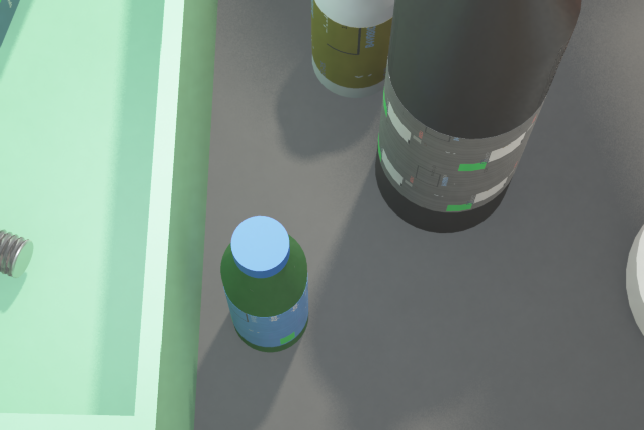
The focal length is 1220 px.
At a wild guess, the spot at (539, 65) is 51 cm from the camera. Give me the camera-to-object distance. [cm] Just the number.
57.1

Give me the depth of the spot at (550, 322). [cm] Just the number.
76.7

